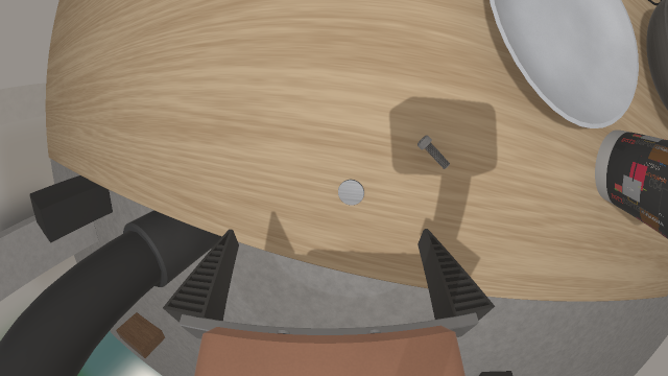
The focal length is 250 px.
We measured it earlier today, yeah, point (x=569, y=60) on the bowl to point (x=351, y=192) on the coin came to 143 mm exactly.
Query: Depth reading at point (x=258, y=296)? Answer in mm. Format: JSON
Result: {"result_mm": 1033}
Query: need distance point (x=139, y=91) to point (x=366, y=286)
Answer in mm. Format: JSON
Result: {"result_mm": 904}
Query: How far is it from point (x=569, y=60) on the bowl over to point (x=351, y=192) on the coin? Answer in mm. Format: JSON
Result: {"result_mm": 143}
